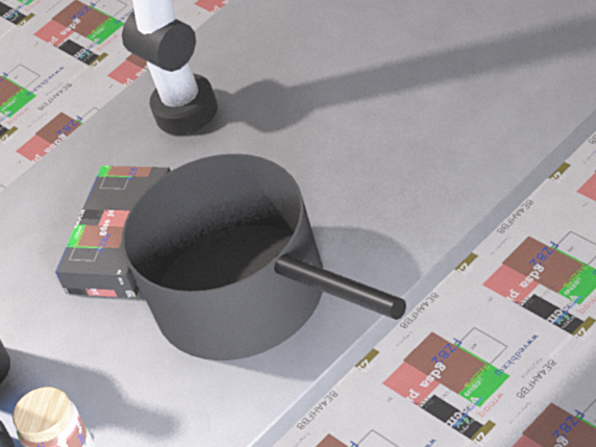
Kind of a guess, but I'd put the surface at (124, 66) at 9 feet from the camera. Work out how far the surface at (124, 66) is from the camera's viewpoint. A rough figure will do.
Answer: ~11 feet
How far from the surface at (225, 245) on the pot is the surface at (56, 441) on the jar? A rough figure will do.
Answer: ~1 foot
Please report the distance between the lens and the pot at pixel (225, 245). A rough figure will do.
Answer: ~7 feet
